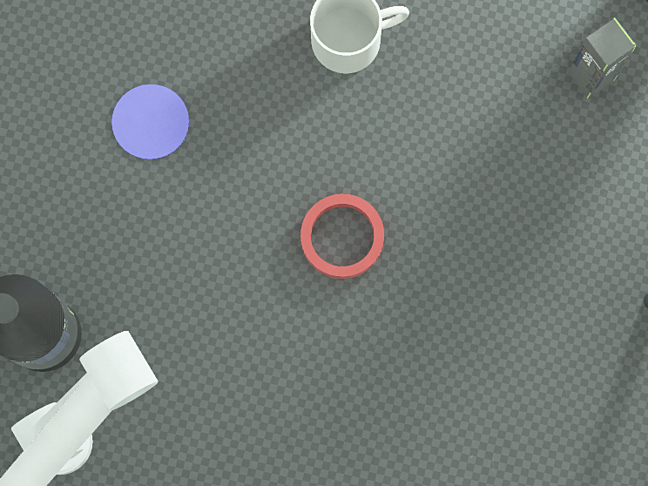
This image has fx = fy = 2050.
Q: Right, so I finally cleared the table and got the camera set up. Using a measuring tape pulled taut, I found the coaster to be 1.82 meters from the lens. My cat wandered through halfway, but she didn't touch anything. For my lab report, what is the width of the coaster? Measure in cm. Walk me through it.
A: Depth = 182.0 cm (from the question)
Endpoints: (112, 121), (188, 121)
Span in pixels = 188 - 112 = 76 px
True span = depth × span in pixels / focal length = 182.0 × 76 / 2050 = 6.7 cm
